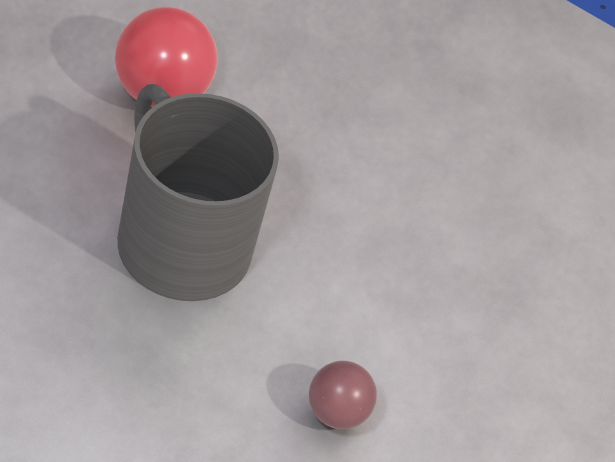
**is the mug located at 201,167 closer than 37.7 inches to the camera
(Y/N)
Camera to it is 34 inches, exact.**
Y

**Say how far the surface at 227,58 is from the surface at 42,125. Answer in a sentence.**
I get 4.6 inches.

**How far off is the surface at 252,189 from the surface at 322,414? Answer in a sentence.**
It comes to 4.8 inches.

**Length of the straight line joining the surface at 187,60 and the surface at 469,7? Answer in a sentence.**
It comes to 8.3 inches.

